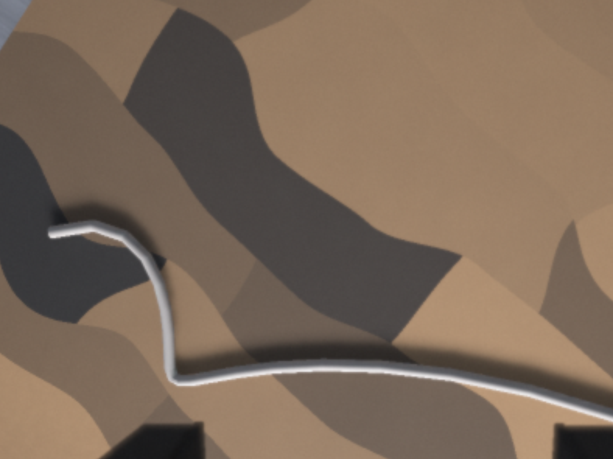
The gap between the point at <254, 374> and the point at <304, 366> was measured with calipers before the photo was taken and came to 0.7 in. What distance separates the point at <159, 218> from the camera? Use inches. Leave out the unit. 10.2
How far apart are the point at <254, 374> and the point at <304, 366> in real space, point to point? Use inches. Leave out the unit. 0.7
